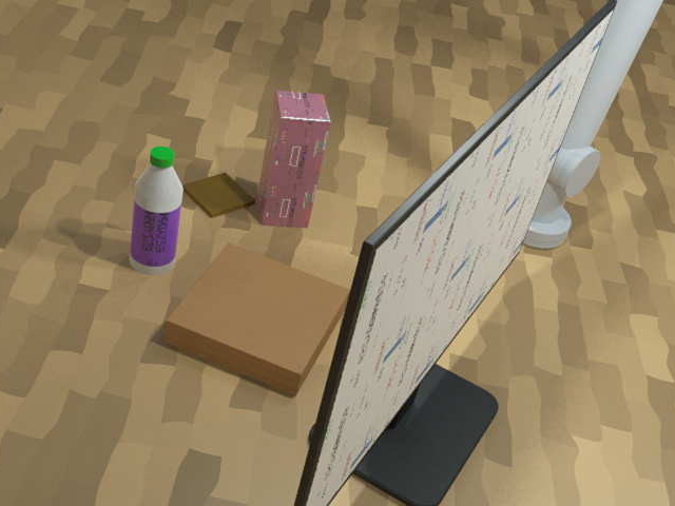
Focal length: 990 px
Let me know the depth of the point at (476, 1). 224.1 centimetres
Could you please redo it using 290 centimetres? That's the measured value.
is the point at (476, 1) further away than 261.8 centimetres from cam Yes
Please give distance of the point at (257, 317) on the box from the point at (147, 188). 27.7 centimetres
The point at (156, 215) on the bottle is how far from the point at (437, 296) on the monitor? 56.7 centimetres
